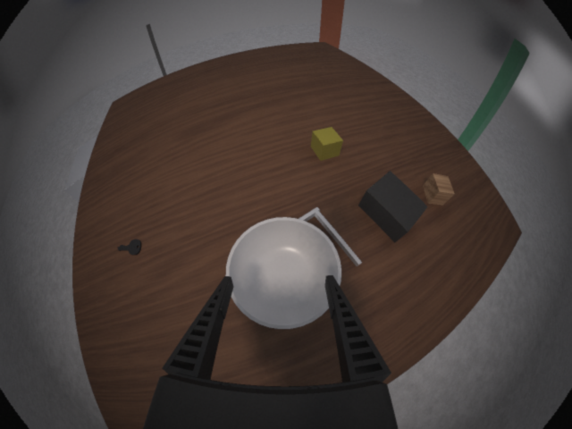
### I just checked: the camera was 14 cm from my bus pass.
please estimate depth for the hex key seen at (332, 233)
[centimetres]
approximately 21.6 cm

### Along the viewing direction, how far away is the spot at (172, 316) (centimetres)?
approximately 17.9 cm

